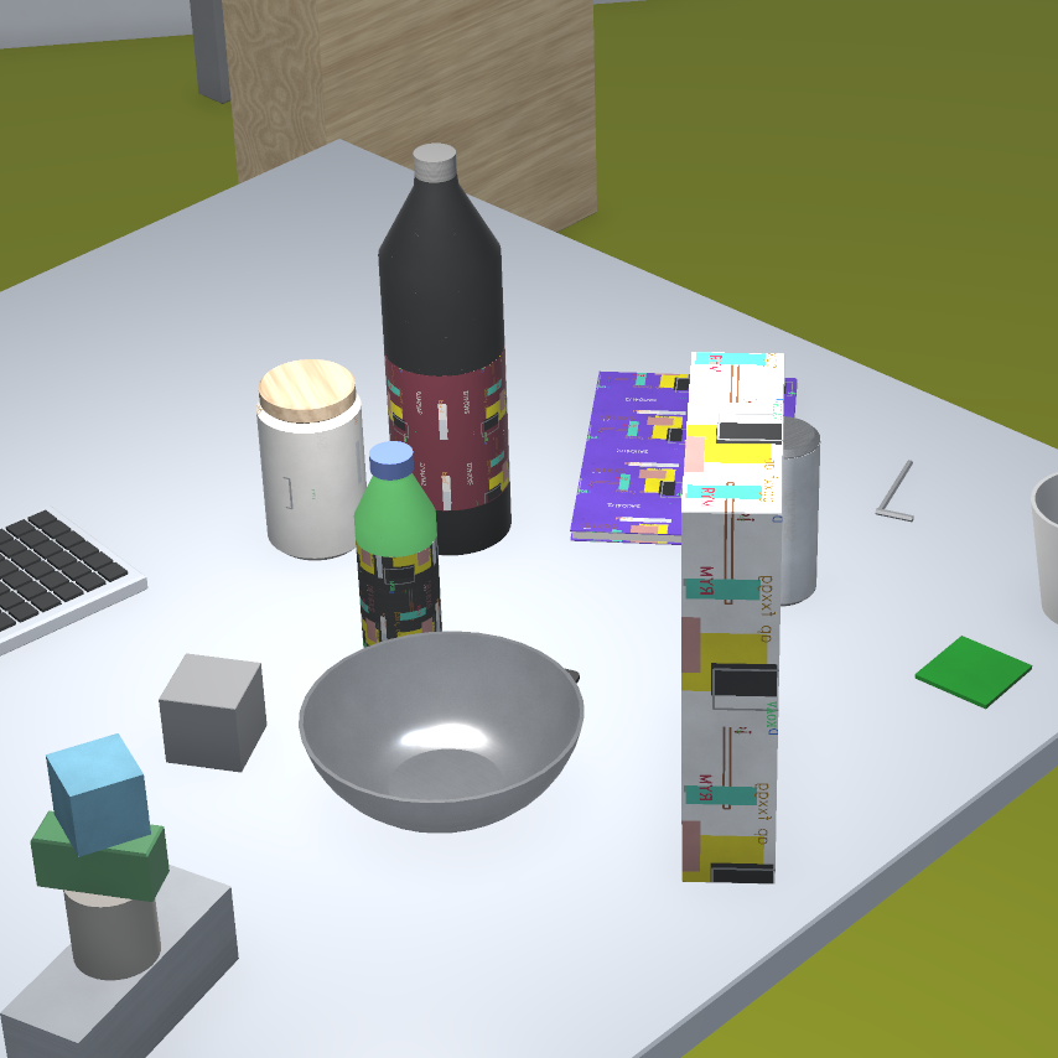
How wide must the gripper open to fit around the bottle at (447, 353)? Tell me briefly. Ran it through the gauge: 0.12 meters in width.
0.12 meters
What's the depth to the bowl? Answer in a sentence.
It's 2.9 meters away.
